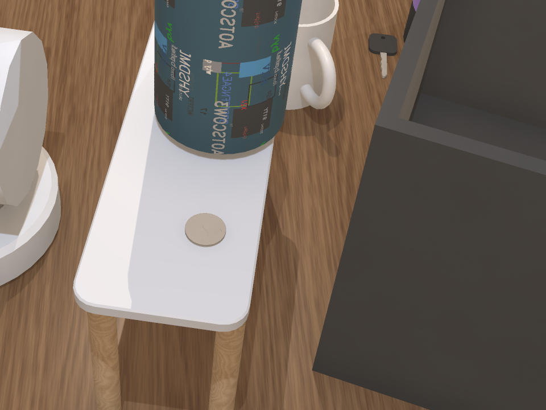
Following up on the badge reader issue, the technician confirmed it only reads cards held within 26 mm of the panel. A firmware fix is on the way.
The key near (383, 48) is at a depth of 799 mm.
